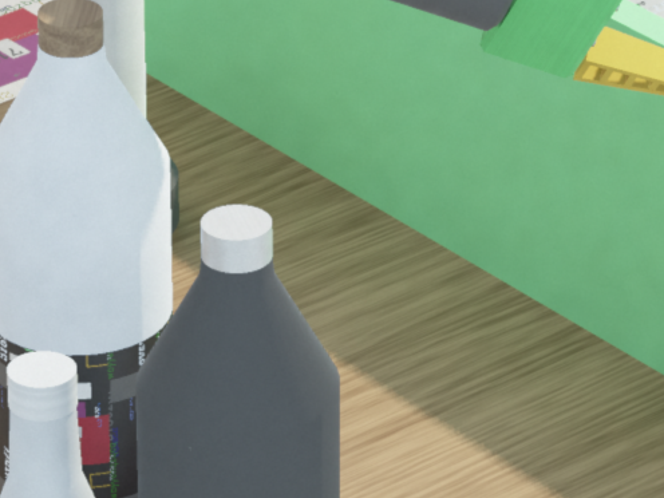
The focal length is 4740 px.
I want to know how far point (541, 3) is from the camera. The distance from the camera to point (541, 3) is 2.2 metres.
2.2 metres
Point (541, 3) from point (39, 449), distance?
approx. 0.33 metres
